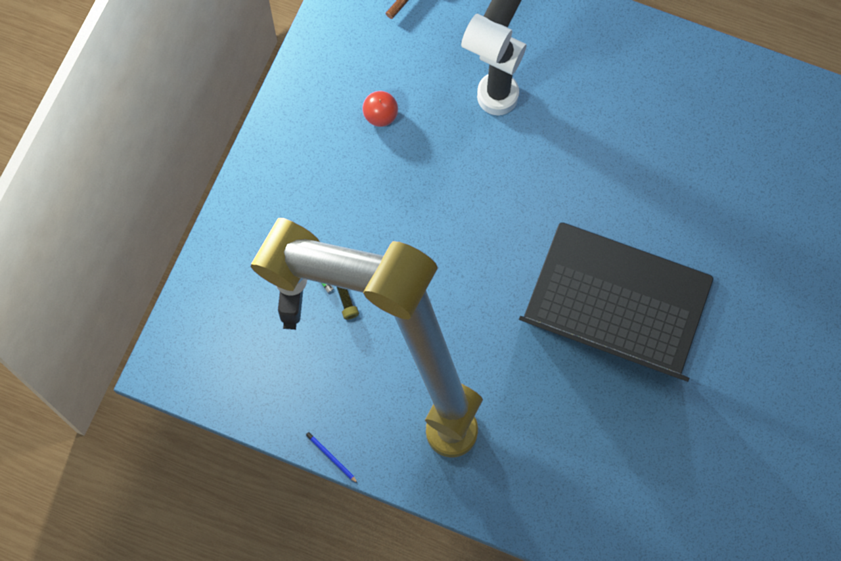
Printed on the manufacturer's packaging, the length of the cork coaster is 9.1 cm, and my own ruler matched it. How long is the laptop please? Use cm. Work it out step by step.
Distance ≈ 268.5 cm
Edge pixels: (541, 270), (696, 327)
Apparent size = √((696 − 541)² + (327 − 270)²) = 165 px
Focal length ≈ 1430 px
Physical size = distance × apparent size ÷ focal length = 268.5 × 165 ÷ 1430 = 31.0 cm
